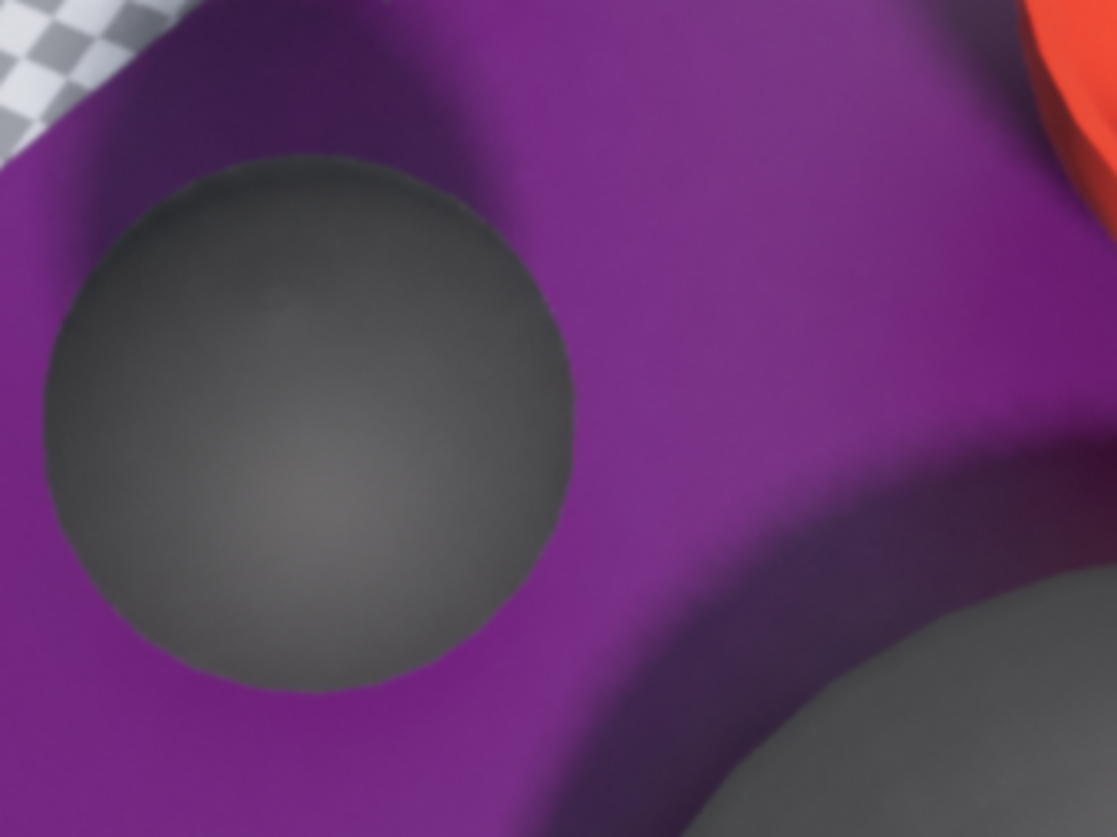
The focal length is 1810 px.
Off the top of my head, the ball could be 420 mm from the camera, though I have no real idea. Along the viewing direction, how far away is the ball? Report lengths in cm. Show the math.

Real size ≈ 6.2 cm
Opposite edges: (44, 423), (571, 423)
Size in pixels = 571 - 44 = 527 px
Depth = focal length × real size / size in pixels = 1810 × 6.2 / 527 = 21.3 cm
